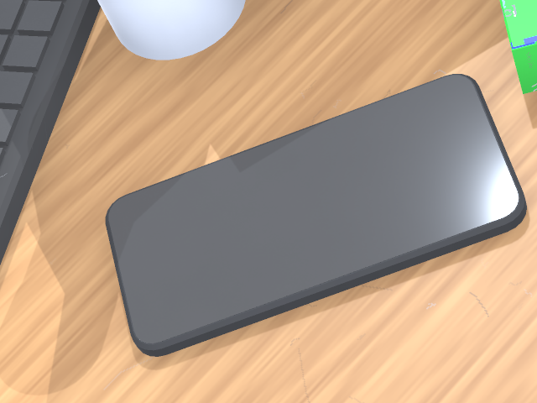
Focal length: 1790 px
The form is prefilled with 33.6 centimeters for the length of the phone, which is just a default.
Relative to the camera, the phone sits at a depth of 67.3 centimeters.
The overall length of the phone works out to 15.4 centimeters.
